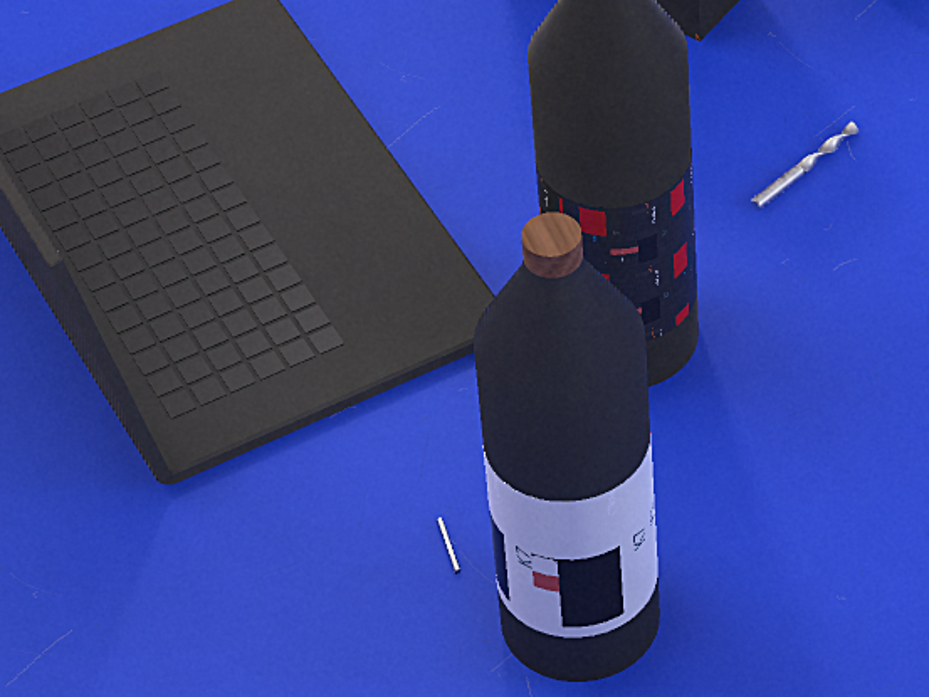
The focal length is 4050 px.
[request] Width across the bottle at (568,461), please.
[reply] 0.3 feet
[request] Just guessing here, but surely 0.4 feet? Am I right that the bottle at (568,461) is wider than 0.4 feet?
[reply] no
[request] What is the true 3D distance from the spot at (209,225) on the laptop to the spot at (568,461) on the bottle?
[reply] 1.4 feet
